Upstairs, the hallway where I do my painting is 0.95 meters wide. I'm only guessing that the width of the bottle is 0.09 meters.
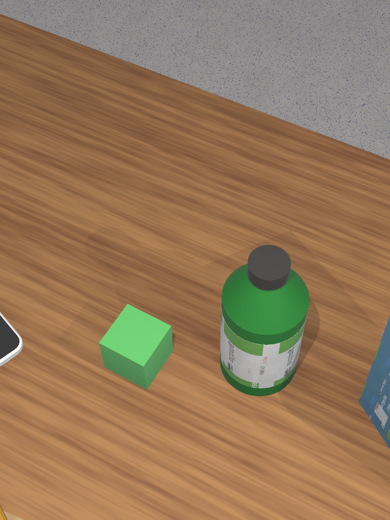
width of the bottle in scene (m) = 0.06
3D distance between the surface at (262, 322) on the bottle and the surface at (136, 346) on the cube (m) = 0.12
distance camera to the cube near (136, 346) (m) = 0.65
